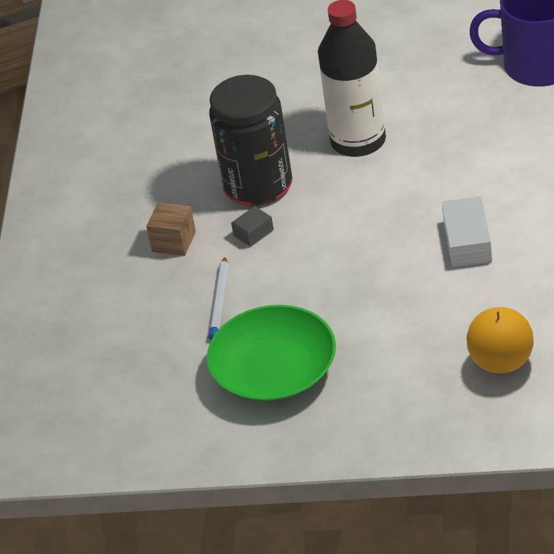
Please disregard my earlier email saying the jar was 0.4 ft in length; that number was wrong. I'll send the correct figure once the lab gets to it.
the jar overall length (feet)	0.5
